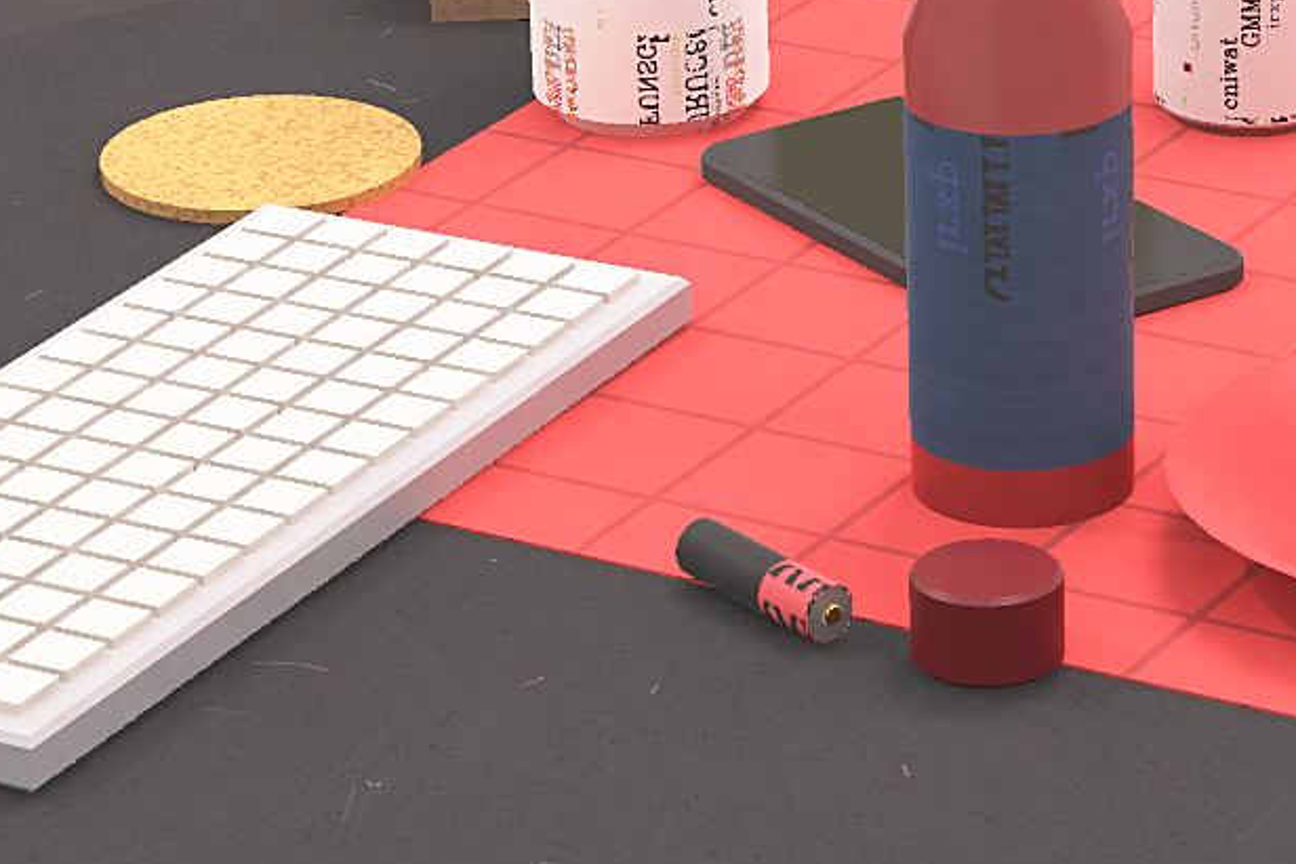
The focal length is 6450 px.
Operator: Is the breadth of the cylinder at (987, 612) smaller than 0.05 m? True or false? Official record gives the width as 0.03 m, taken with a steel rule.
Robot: True
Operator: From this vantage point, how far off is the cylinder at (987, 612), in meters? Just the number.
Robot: 1.26
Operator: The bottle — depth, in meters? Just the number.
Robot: 1.31
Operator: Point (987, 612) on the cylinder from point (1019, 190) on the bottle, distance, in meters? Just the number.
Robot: 0.1
